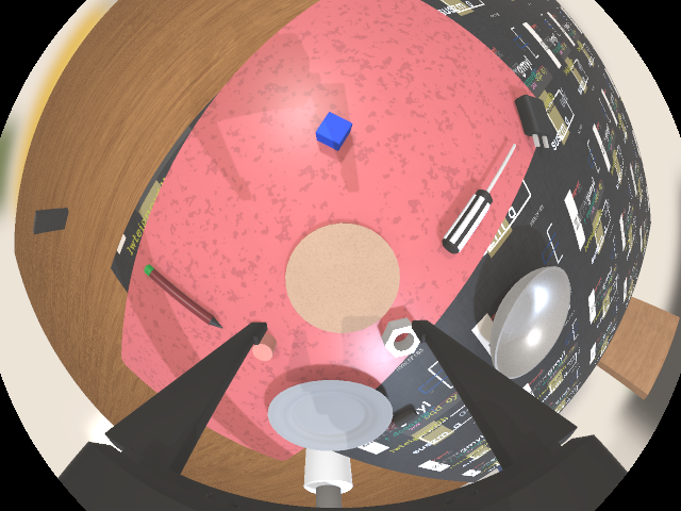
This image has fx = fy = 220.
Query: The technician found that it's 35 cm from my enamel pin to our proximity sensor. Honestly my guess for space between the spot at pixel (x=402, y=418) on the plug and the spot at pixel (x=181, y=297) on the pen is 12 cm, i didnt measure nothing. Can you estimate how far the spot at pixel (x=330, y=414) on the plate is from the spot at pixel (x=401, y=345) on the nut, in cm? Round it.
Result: roughly 13 cm
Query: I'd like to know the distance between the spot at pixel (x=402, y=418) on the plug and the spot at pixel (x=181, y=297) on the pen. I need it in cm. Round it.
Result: roughly 29 cm
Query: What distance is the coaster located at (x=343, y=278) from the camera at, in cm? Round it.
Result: roughly 19 cm
